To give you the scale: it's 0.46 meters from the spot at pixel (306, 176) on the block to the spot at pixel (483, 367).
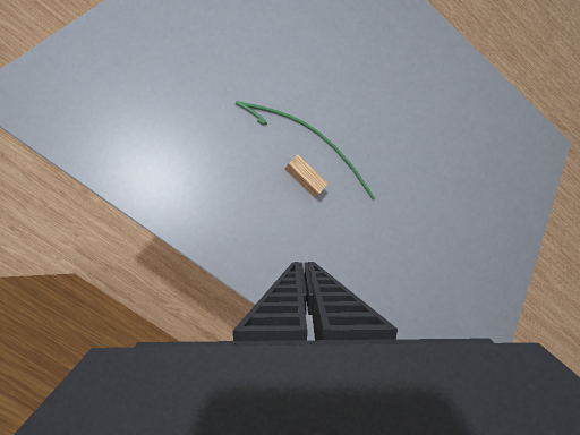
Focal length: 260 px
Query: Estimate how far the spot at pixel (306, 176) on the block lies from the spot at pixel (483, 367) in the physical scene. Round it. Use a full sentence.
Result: Between the spot at pixel (306, 176) on the block and the spot at pixel (483, 367), the distance is 0.46 meters.
